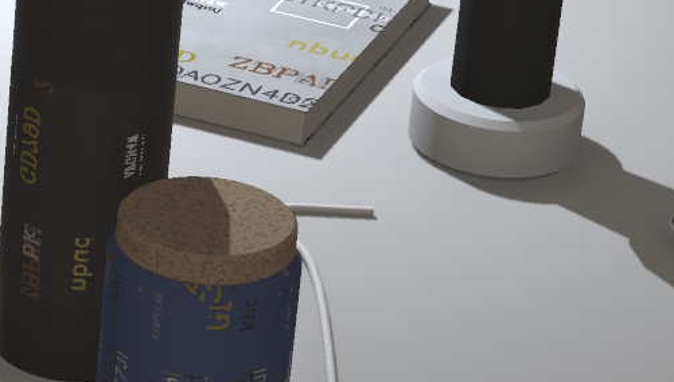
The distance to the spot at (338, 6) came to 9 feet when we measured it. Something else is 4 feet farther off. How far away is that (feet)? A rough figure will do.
13

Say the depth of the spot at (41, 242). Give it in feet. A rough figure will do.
7

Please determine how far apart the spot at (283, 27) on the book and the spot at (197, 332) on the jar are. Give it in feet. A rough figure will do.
2

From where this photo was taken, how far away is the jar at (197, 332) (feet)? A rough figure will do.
7

